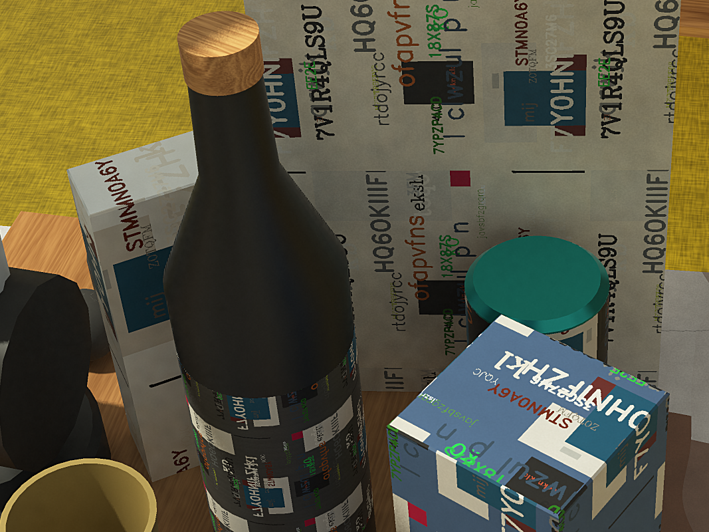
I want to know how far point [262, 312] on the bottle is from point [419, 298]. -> Roughly 198 millimetres.
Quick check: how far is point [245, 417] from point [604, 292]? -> Close to 179 millimetres.
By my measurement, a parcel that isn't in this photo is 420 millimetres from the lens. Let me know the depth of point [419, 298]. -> 838 millimetres.
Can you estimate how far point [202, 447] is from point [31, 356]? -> About 100 millimetres, straight-line.
